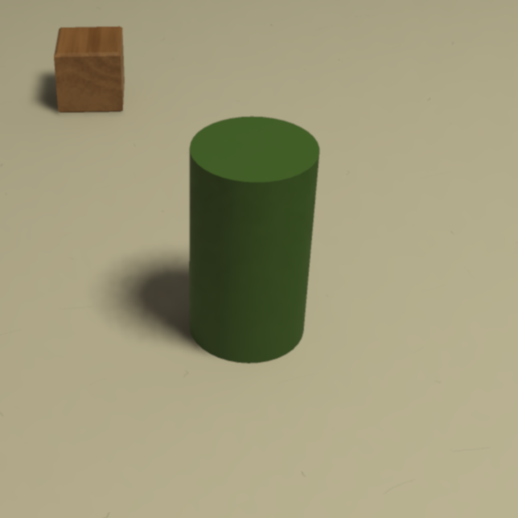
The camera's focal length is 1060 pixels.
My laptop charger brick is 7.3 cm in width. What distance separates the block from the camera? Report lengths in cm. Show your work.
Actual size ~ 3.6 cm
Endpoints: (55, 70), (123, 68)
Apparent size = sqrt((123 - 55)**2 + (70 - 68)**2) = 68 px
Depth = focal length * actual size / apparent size = 1060 * 3.6 / 68 = 56.1 cm
